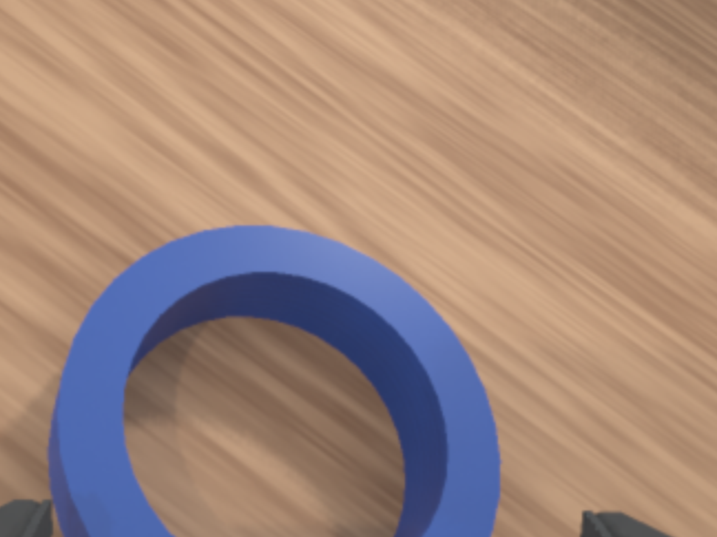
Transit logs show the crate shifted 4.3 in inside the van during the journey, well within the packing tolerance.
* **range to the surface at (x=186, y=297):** 8.2 in
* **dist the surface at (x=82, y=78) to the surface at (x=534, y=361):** 6.1 in
